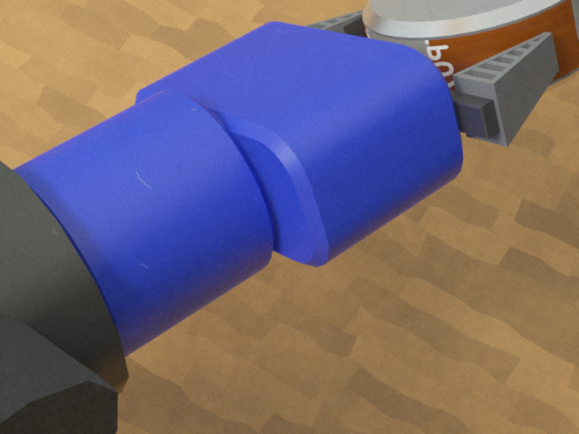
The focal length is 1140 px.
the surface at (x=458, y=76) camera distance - 14.1 in
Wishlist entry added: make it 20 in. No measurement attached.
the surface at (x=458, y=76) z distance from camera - 14.1 in
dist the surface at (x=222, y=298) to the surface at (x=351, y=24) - 6.1 in
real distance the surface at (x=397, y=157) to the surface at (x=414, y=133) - 0.4 in
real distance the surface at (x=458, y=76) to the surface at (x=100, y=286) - 5.1 in
